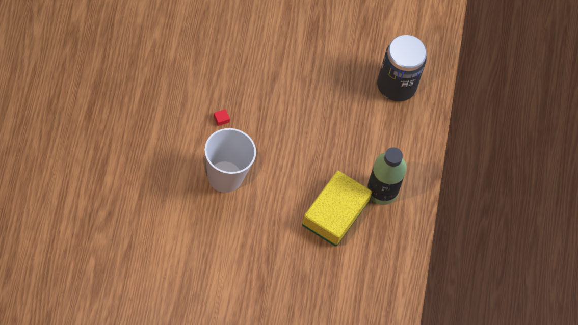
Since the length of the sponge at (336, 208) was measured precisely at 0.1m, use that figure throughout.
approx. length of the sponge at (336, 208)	0.1m
